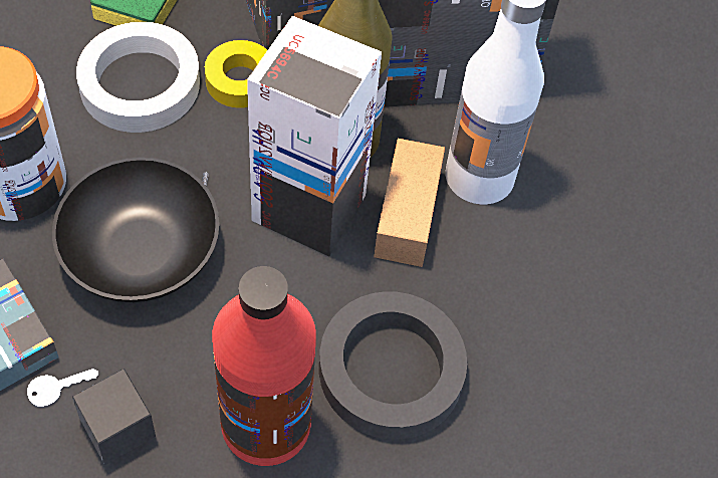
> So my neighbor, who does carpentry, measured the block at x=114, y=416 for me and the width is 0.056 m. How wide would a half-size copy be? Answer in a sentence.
It works out to 0.028 m.
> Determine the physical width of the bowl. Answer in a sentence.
The physical width of the bowl comes out to 0.166 m.
